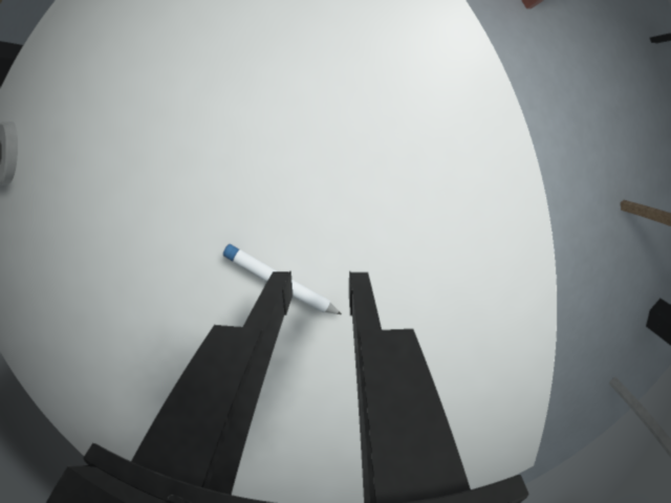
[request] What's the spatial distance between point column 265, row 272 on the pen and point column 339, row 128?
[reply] 10.9 cm
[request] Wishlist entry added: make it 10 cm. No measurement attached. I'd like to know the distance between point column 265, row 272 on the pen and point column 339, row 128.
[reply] 10.9 cm
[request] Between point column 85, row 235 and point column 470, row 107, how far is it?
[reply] 35.4 cm
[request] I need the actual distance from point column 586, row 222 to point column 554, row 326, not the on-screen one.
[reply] 139.4 cm
